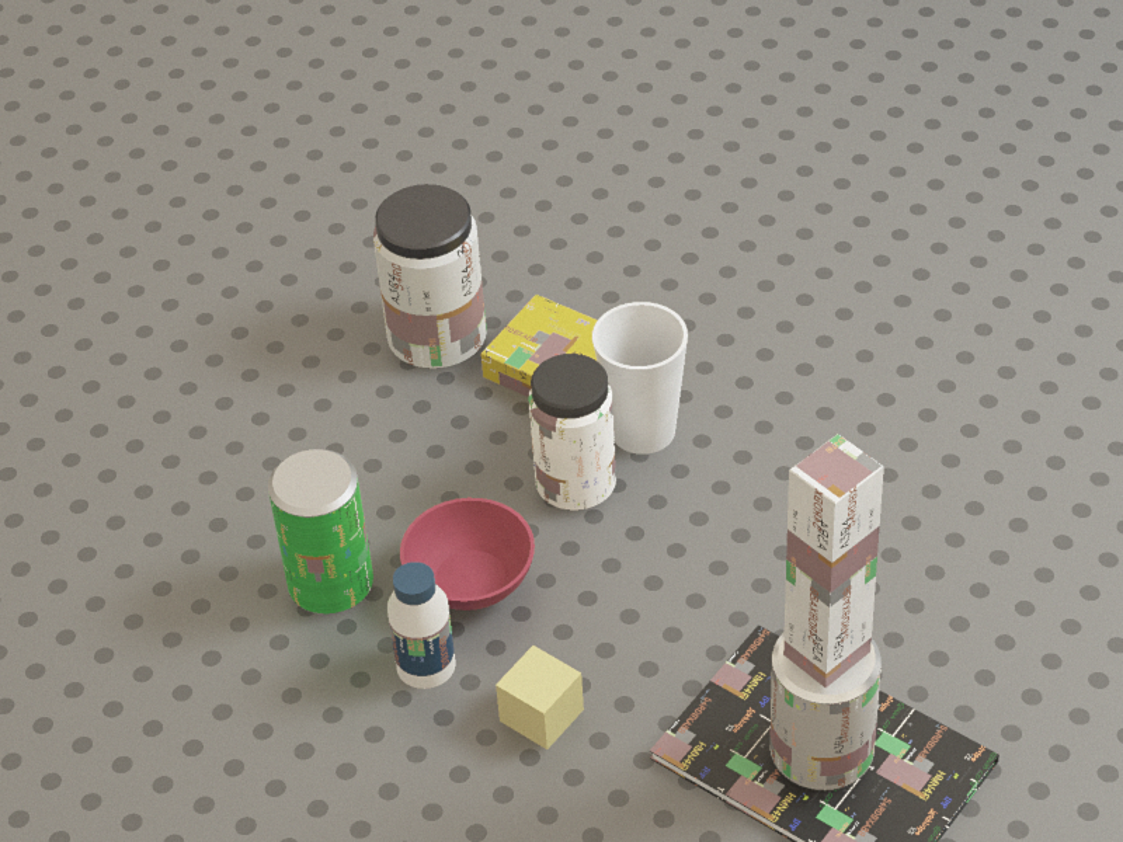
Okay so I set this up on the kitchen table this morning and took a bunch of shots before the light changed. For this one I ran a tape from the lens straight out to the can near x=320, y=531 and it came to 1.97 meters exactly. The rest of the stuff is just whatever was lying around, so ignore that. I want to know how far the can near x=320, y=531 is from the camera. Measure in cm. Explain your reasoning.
Depth ≈ 197.0 cm (from the question)
There's nothing to calculate: the depth is 197.0 cm.
